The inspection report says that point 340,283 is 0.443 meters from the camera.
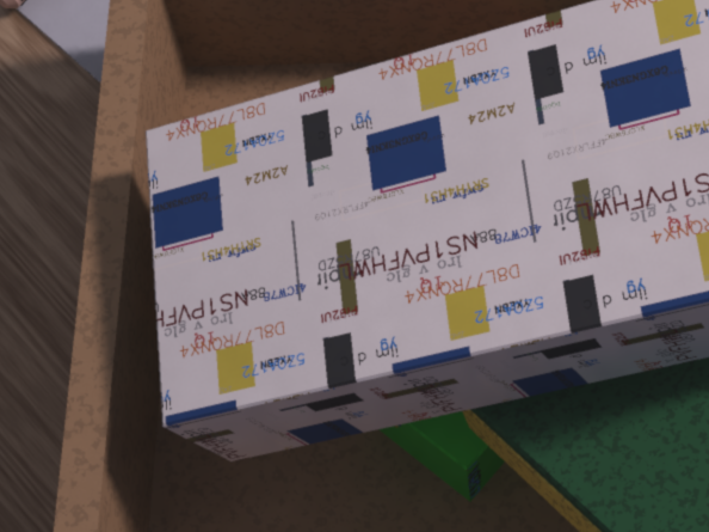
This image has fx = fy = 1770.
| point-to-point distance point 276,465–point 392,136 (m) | 0.122 |
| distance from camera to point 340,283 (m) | 0.443 |
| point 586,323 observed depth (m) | 0.414 |
